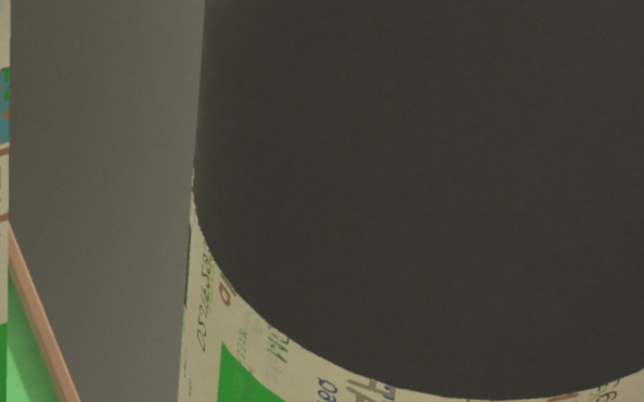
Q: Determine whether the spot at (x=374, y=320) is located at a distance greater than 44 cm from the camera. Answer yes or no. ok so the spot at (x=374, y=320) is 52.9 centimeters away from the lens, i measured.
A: yes
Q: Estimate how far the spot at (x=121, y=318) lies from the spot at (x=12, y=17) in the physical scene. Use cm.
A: ~11.4 cm
